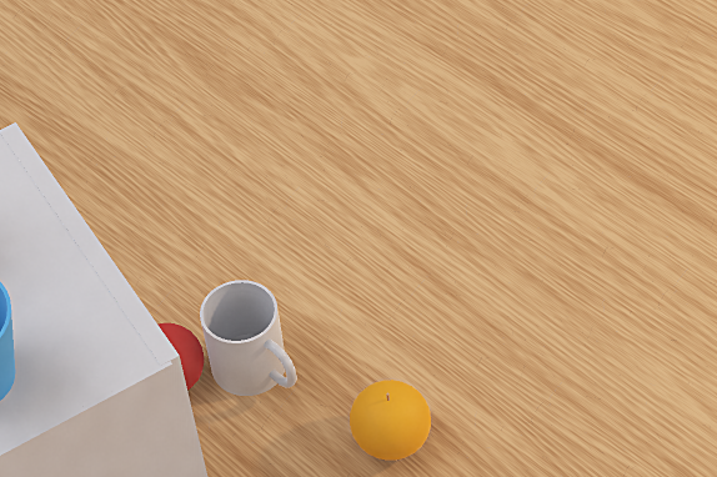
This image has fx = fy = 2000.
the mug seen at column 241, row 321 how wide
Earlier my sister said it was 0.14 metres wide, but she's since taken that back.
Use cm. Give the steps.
Depth ≈ 203.1 cm
Endpoints: (207, 346), (280, 329)
Apparent size = √((280 - 207)² + (346 - 329)²) = 75 px
Physical size = depth · apparent size / focal length = 203.1 · 75 / 2000 = 7.6 cm
